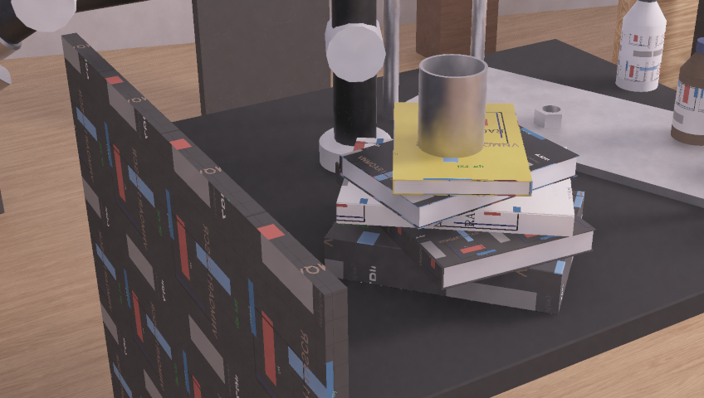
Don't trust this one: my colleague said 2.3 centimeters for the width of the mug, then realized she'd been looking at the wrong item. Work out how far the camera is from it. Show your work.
Real span: about 6.4 cm
Opposite edges: (418, 104), (485, 107)
Apparent span = sqrt((485 - 418)^2 + (107 - 104)^2) = 67 px
Focal length: about 1030 px
Depth = focal length * real span / apparent span = 1030 * 6.4 / 67 = 98.4 cm
